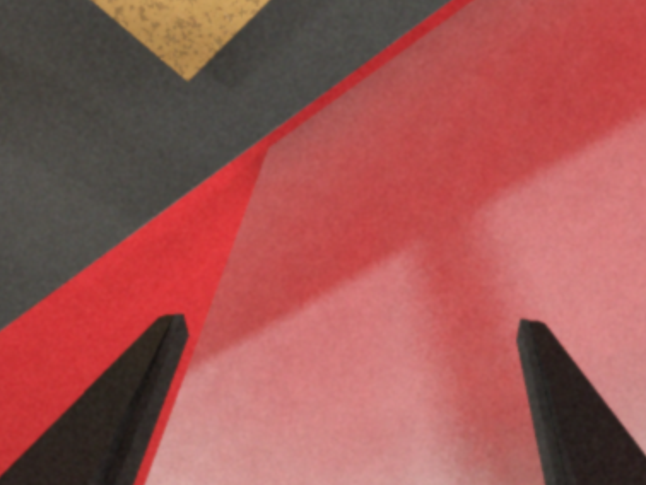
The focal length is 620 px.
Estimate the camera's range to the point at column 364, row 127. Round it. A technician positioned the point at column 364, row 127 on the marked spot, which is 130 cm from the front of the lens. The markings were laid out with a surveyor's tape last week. 130 cm.
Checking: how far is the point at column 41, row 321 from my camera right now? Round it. 229 cm.
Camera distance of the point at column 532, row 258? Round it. 69 cm.
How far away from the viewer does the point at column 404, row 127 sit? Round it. 116 cm.
